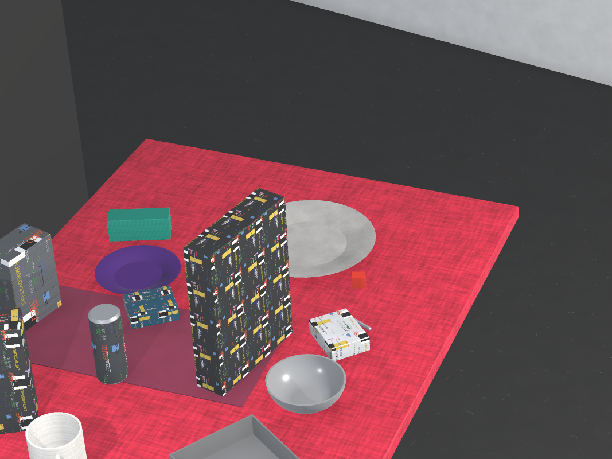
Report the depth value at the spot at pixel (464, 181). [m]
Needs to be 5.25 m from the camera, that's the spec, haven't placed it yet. approximately 4.53 m
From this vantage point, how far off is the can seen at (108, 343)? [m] approximately 2.56 m
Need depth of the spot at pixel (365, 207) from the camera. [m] approximately 3.03 m
